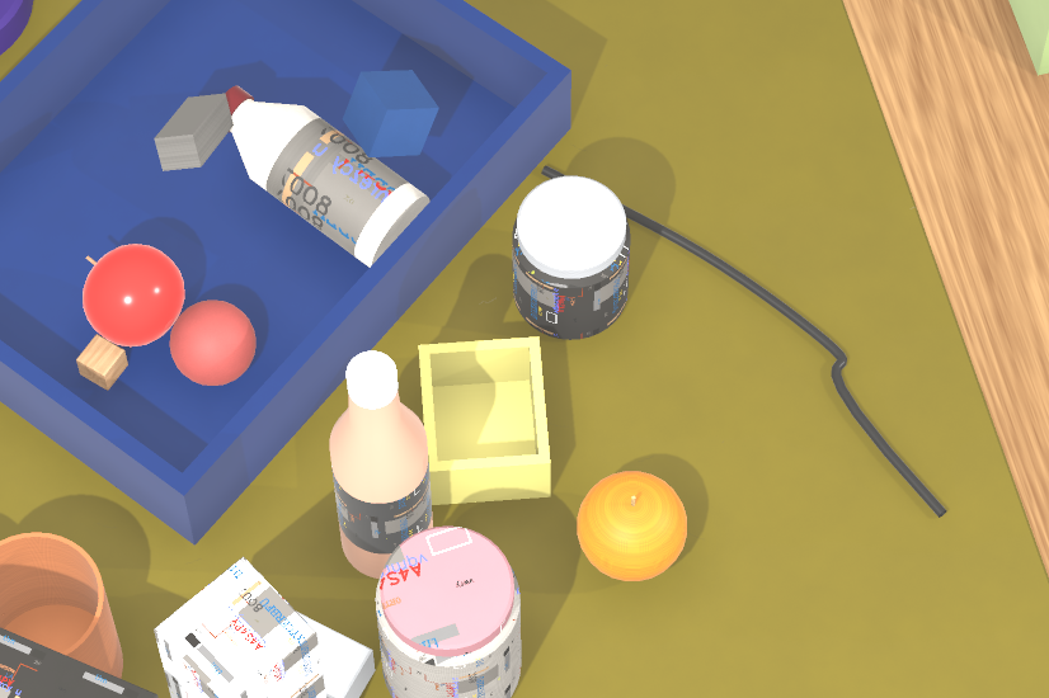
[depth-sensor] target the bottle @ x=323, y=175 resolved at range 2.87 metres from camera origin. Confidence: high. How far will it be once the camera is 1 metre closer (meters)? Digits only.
1.87

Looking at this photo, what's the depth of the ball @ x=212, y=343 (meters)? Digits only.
2.82

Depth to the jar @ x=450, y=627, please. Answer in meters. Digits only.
2.59

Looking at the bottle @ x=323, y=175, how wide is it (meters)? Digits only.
0.08

